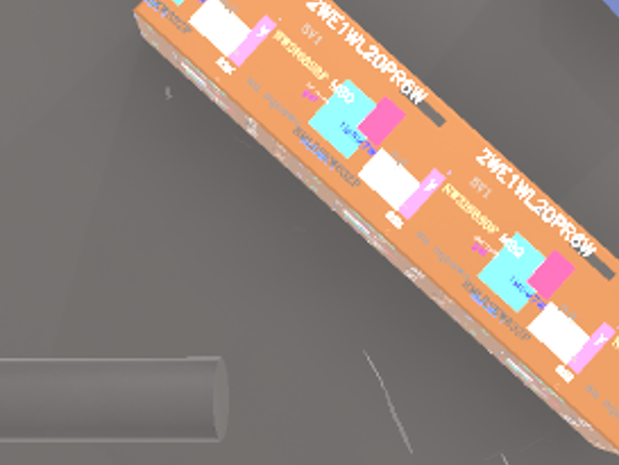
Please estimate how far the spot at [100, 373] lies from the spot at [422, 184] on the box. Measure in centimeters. 10 cm.
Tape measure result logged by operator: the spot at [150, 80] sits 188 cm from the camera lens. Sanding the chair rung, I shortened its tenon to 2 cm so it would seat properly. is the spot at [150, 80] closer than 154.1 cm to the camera No.
